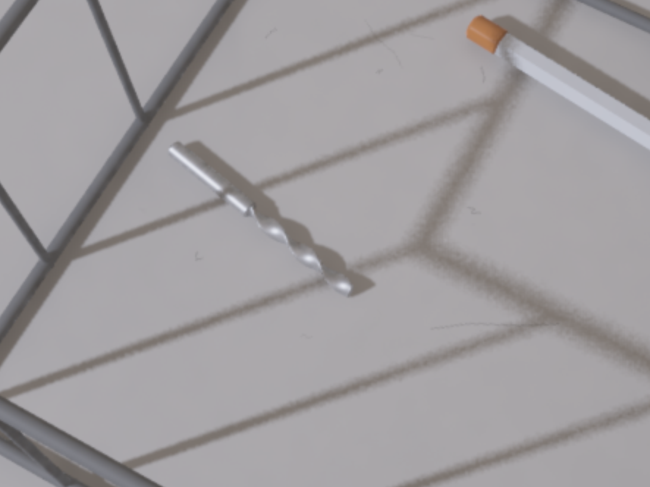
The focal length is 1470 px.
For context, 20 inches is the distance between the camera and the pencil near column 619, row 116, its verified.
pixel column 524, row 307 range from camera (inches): 19
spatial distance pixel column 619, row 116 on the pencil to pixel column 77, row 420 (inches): 8
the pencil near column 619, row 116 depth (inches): 20
